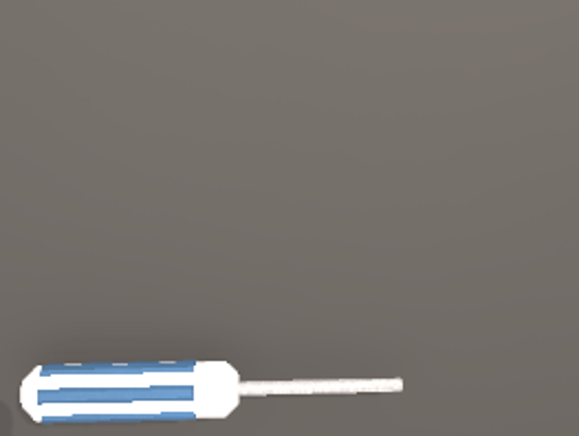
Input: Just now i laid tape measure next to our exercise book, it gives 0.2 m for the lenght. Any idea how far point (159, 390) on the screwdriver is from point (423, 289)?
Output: 0.07 m
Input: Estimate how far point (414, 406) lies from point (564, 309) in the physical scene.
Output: 0.05 m
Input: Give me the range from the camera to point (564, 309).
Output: 0.19 m
